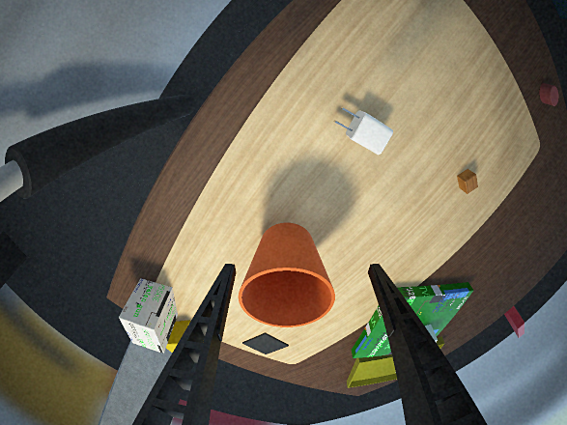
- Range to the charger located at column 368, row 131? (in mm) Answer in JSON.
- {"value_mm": 176}
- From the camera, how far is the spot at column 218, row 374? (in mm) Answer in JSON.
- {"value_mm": 2159}
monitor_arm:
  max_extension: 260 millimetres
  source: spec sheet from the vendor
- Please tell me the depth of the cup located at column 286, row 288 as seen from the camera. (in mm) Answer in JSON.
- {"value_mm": 248}
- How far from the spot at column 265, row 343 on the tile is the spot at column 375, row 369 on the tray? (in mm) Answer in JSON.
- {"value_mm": 312}
